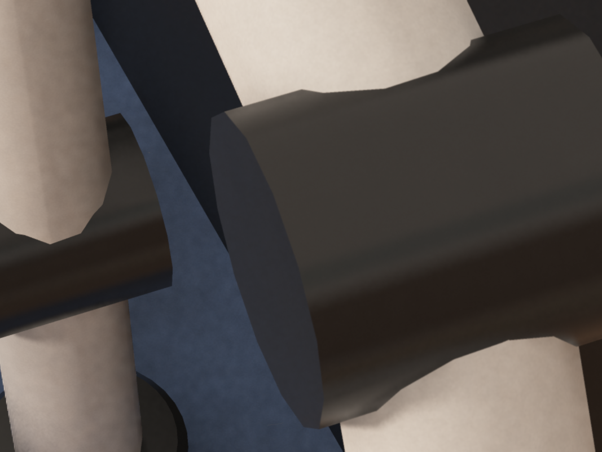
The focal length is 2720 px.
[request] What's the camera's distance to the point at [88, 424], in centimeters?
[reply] About 102.2 cm.
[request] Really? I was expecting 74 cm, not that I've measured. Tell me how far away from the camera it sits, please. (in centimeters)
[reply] About 102.2 cm from the camera.
